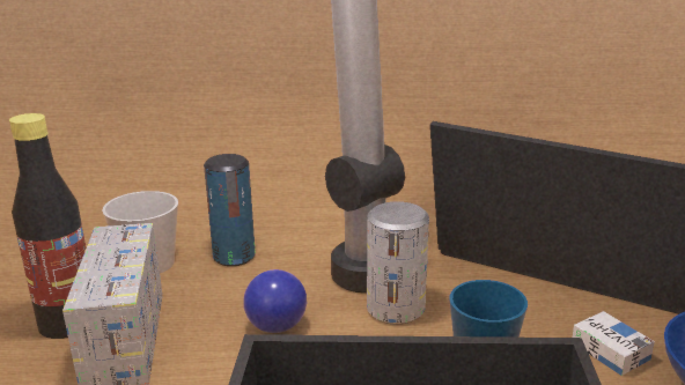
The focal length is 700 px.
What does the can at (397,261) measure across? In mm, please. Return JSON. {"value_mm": 63}
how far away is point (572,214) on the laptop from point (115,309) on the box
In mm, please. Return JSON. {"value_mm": 481}
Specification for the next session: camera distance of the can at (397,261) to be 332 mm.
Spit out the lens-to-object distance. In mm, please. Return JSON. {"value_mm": 728}
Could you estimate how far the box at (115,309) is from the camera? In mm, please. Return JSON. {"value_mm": 621}
